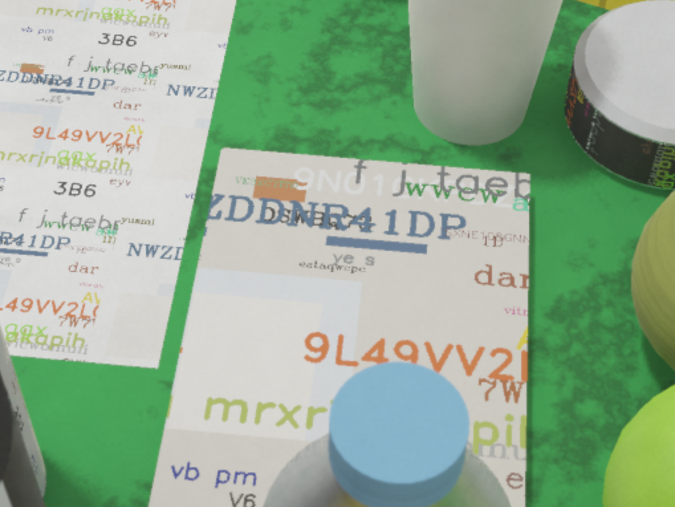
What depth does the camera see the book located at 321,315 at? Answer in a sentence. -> In camera coordinates, the book located at 321,315 has a depth of 0.5 metres.
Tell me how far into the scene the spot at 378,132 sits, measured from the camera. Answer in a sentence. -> Along the camera's viewing axis, the spot at 378,132 is 0.575 metres out.
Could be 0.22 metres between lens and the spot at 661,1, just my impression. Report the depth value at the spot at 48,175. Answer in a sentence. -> Measured from the camera, the spot at 48,175 is 0.556 metres away.
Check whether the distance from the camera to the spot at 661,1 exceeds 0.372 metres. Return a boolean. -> true
